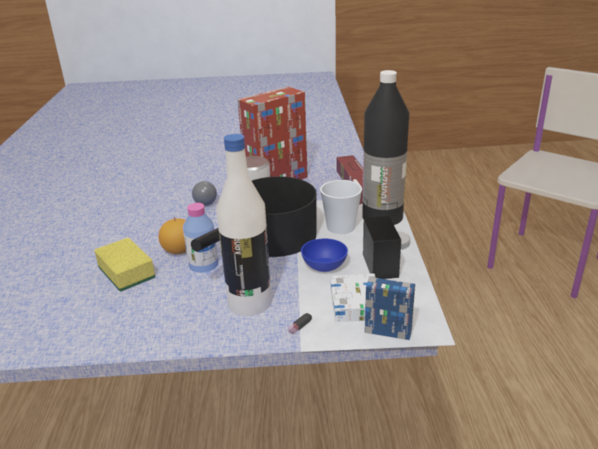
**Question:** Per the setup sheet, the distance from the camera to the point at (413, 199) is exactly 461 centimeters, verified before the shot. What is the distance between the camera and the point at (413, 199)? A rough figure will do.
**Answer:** 461 centimeters

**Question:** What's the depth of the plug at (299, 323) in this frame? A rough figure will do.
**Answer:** approximately 127 centimeters

